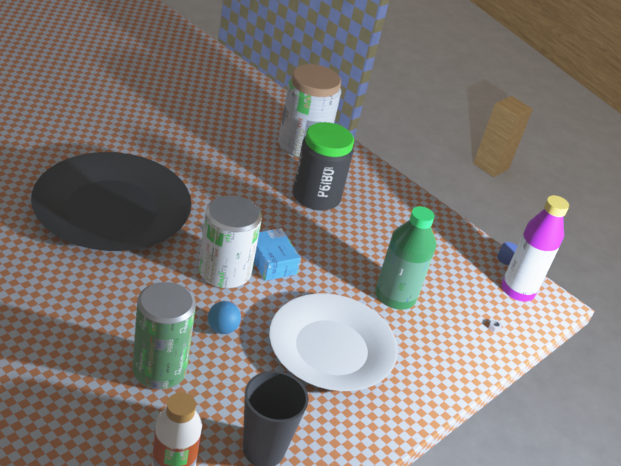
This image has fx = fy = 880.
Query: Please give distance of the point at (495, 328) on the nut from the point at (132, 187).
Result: Approx. 570 mm.
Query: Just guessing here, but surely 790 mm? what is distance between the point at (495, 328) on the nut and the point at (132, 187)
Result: Approx. 570 mm.
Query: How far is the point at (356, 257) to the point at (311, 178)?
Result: Approx. 139 mm.
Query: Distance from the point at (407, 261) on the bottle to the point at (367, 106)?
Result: Approx. 2275 mm.
